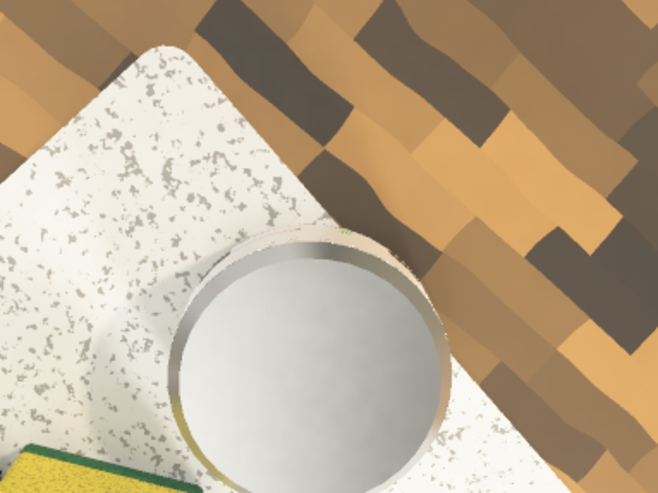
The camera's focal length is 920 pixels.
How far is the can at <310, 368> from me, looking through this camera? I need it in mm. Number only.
268
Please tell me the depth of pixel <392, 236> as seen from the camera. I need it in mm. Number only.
297
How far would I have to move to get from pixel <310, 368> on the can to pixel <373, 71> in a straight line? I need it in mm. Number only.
93
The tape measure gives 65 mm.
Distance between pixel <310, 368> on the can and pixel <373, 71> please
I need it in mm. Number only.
65
